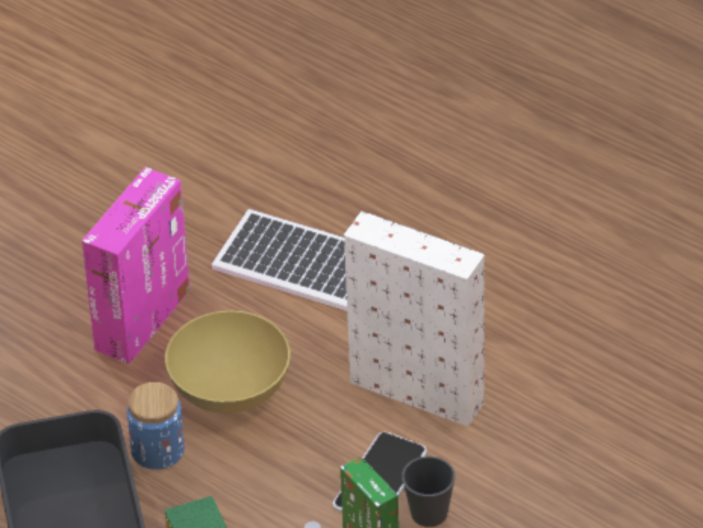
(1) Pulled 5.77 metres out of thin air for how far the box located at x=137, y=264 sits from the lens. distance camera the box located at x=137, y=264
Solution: roughly 5.19 metres
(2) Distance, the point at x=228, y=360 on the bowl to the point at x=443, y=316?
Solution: roughly 0.4 metres
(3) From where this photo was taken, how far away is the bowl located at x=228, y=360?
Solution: roughly 5.27 metres
